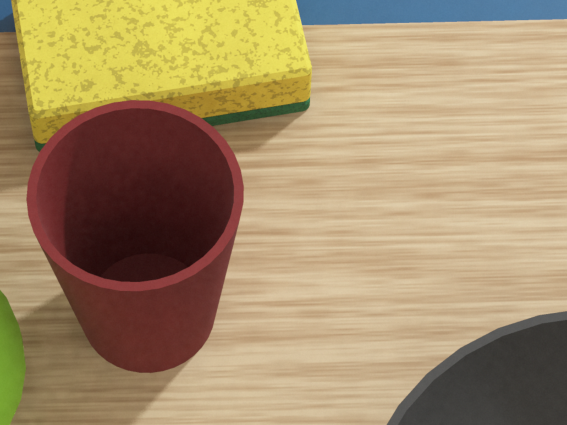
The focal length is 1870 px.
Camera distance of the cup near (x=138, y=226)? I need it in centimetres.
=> 64
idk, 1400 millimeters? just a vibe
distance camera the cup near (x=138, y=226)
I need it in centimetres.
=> 64
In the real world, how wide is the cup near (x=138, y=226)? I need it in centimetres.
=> 6.4
